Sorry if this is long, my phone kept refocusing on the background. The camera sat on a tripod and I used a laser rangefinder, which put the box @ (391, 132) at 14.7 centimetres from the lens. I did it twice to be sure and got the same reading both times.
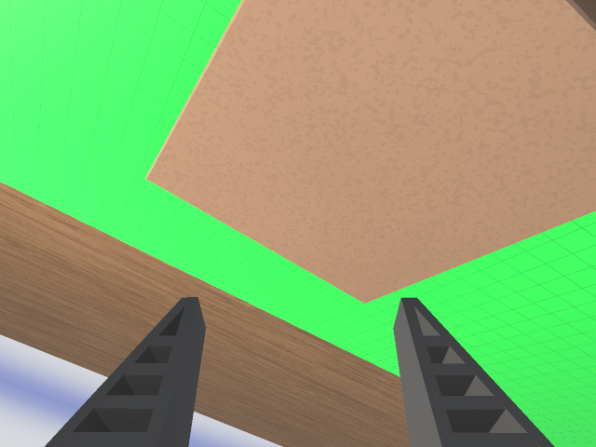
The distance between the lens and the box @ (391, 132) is 14.7 centimetres.
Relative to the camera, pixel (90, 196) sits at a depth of 27.1 centimetres.
